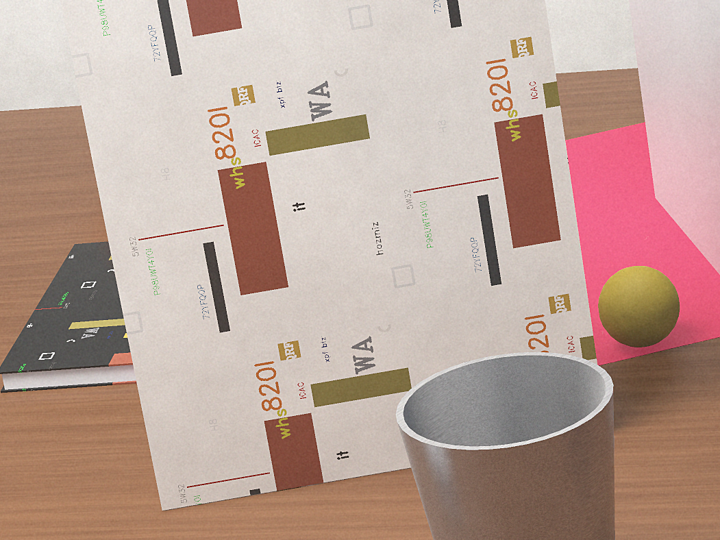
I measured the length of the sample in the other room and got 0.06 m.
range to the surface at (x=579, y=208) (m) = 1.92
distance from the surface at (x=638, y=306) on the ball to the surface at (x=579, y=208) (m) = 0.21
